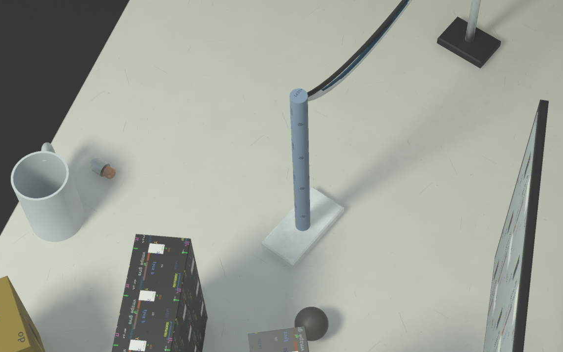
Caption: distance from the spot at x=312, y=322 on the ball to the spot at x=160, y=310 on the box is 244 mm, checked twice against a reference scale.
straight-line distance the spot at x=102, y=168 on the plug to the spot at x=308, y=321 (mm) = 369
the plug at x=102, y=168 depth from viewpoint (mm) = 1512
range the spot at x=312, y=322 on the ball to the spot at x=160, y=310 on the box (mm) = 244
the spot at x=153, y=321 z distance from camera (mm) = 1179
